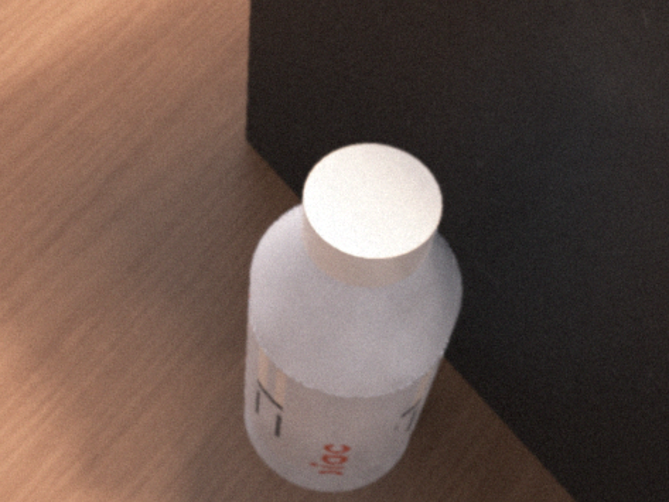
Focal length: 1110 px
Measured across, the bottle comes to 4.9 centimeters.
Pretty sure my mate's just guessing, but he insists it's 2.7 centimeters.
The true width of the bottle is 4.9 centimeters.
